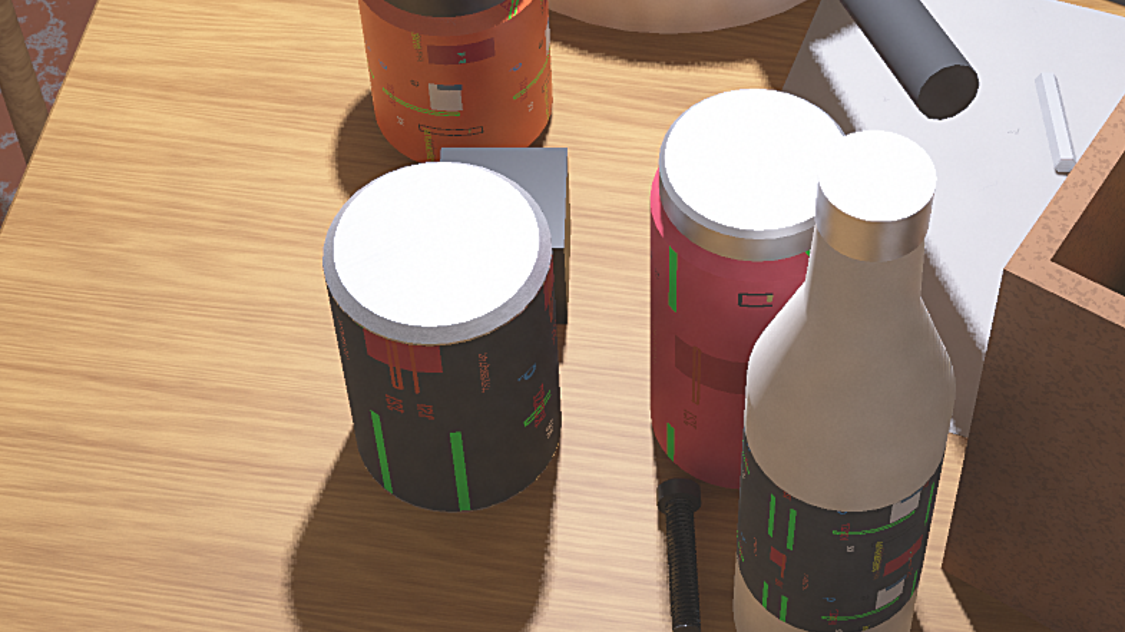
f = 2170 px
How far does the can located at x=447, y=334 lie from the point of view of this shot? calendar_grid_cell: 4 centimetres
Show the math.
True span ~ 7.2 cm
Edges: (337, 343), (556, 331)
Apparent span = sqrt((556 - 337)**2 + (343 - 331)**2) = 219 px
Distance from the camera = focal length * true span / apparent span = 2170 * 7.2 / 219 = 71.3 cm
